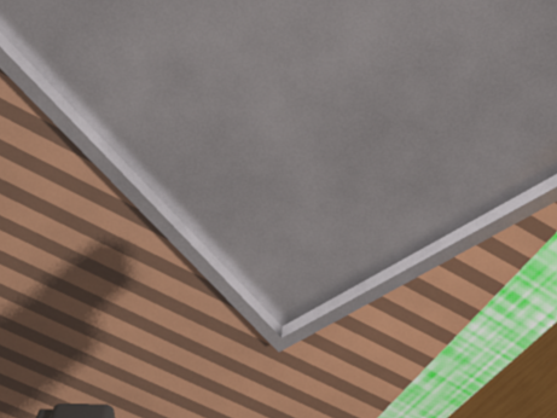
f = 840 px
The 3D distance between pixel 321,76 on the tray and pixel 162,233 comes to 9.3 centimetres.
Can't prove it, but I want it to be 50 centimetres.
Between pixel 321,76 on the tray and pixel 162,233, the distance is 9.3 centimetres.
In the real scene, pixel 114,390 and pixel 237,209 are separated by 11.6 centimetres, point to point.
